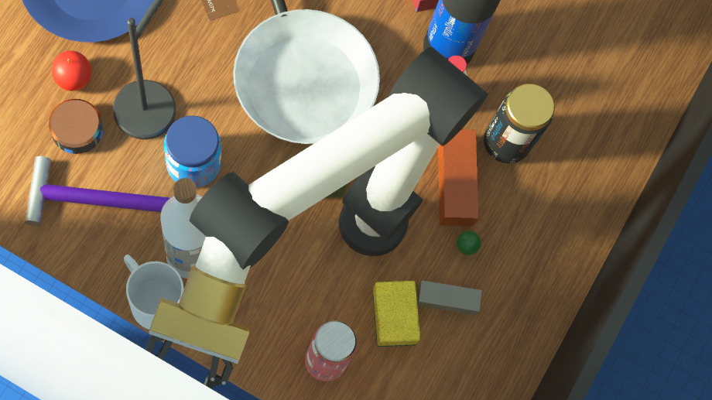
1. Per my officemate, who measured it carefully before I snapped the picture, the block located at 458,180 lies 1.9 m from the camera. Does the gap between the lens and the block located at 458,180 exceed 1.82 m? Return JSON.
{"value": true}
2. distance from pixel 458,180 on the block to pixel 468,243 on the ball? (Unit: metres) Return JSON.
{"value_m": 0.12}
